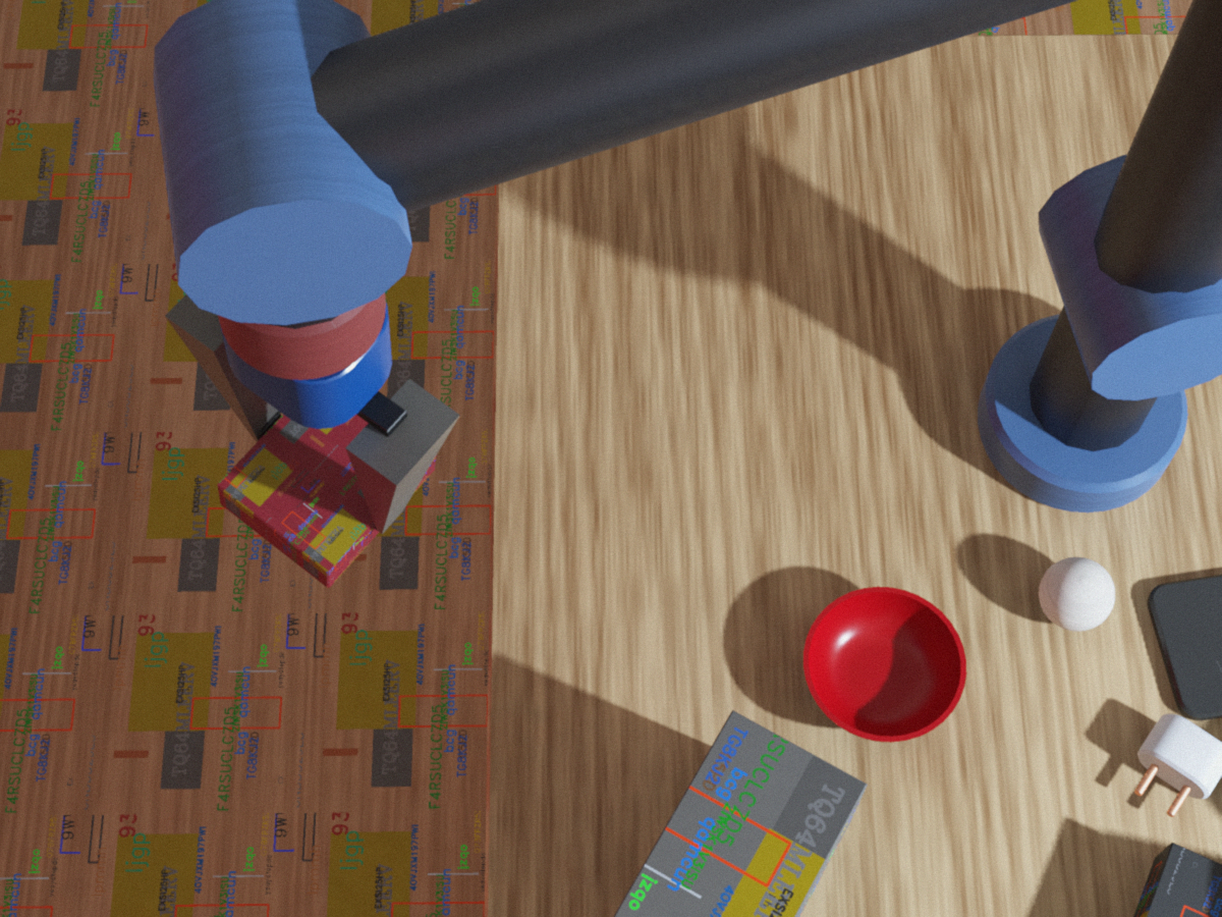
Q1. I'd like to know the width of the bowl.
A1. 8.5 cm

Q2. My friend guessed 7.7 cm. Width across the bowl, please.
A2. 8.5 cm

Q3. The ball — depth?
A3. 103.2 cm

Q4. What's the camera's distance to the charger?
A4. 100.8 cm

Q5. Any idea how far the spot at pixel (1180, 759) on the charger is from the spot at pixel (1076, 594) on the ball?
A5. 9.9 cm

